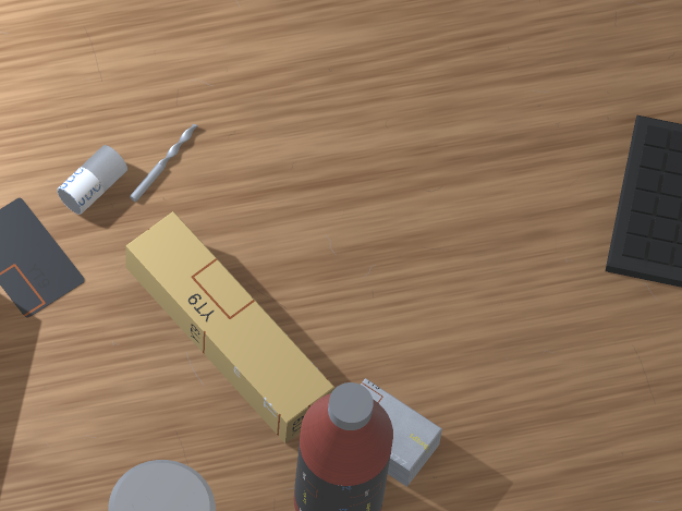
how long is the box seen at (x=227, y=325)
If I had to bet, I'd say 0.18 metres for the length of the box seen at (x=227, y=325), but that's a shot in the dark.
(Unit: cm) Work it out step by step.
Depth ≈ 258.0 cm
Edge pixels: (144, 232), (306, 411)
Size in the image = √((306 - 144)² + (411 - 232)²) = 241 px
Focal length ≈ 3550 px
Physical size = depth × size in the image / focal length = 258.0 × 241 / 3550 = 17.5 cm
